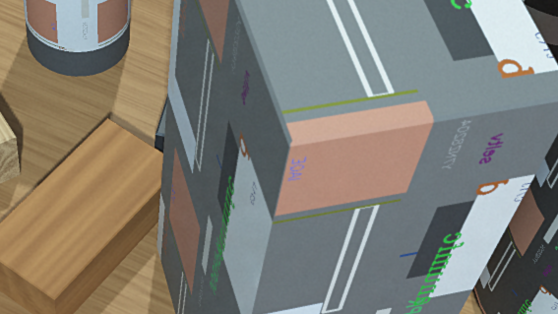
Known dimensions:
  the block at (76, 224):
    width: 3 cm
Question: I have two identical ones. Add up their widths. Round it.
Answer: 6 cm.

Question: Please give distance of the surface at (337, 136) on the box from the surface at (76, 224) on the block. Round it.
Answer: Around 13 cm.

